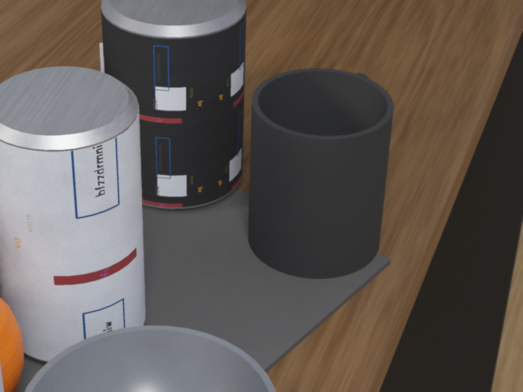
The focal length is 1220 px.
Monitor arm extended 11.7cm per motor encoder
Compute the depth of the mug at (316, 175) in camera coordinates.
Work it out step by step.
Real span ≈ 10.6 cm
Edges: (316, 278), (324, 68)
Apparent span = √((324 - 316)² + (278 - 68)²) = 210 px
Depth = focal length · real span / apparent span = 1220 · 10.6 / 210 = 61.6 cm
